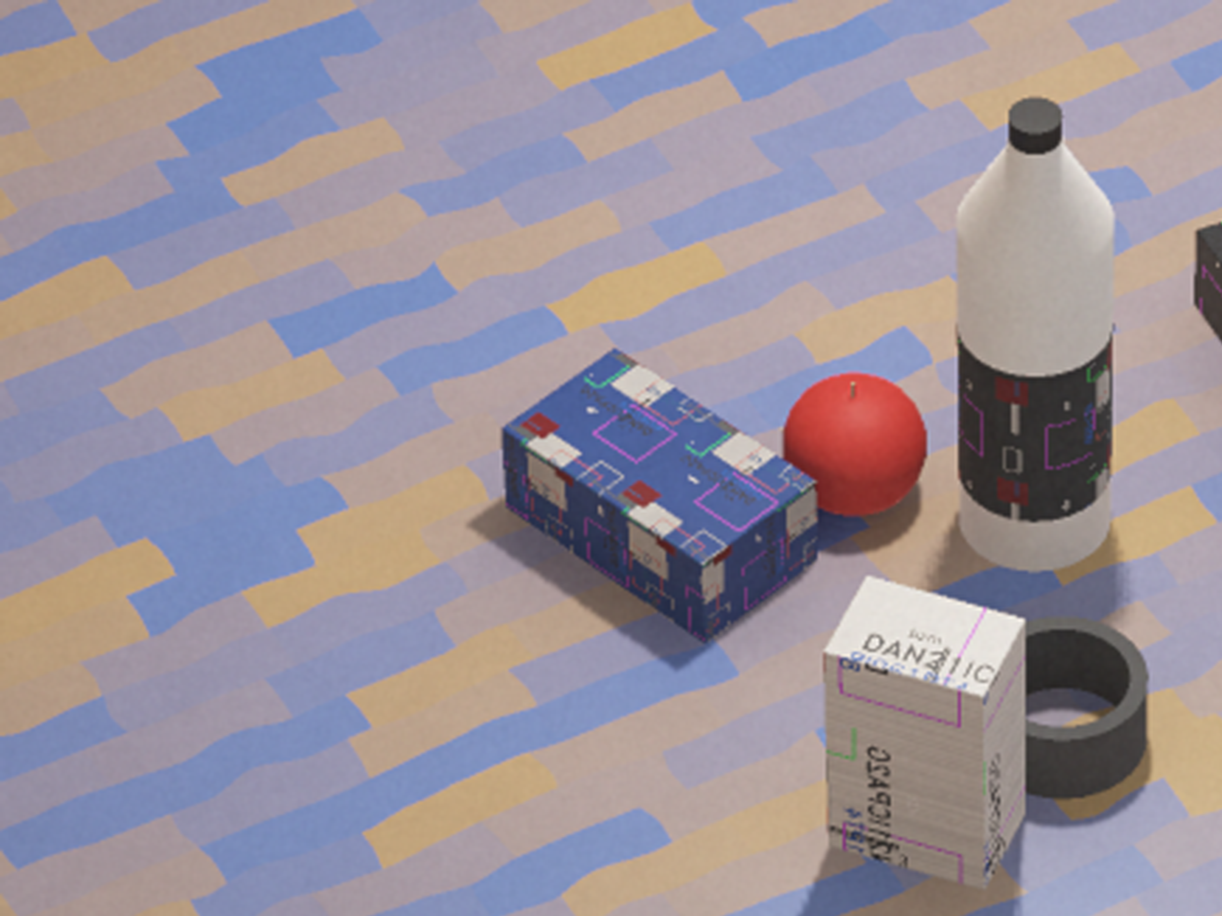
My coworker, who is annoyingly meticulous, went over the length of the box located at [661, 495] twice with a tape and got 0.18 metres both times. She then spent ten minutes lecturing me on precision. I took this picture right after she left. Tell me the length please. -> 0.18 metres.
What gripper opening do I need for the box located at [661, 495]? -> 0.11 metres.
